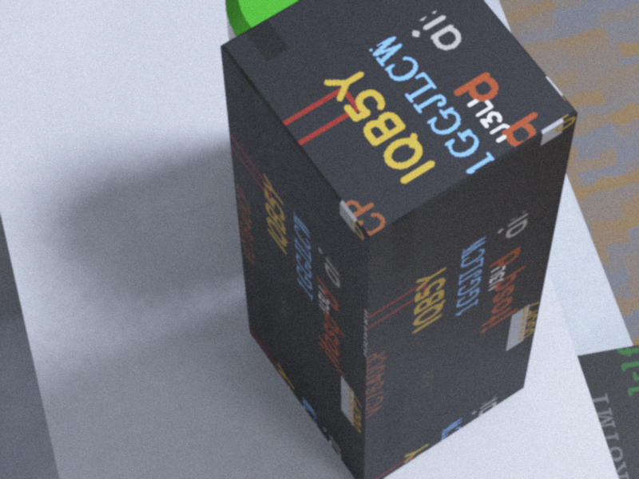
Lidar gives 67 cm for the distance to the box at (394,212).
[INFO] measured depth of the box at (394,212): 67 cm
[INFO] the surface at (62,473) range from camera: 88.3 cm
